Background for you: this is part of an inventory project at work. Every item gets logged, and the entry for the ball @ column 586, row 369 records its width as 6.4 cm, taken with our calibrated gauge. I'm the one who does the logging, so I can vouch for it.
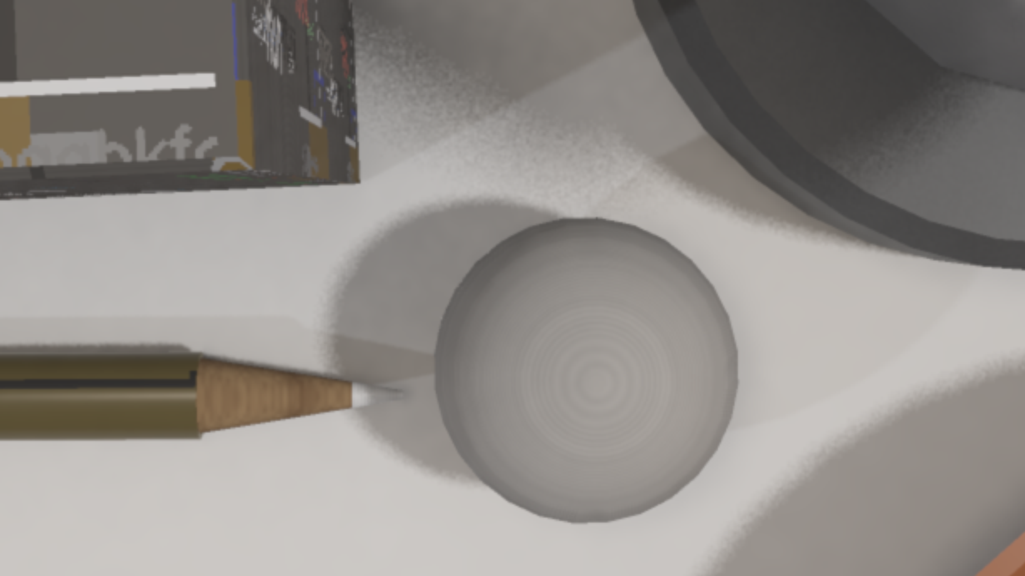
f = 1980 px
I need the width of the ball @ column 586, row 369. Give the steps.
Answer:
Real size: about 6.4 cm (given)
So the width is 6.4 cm.
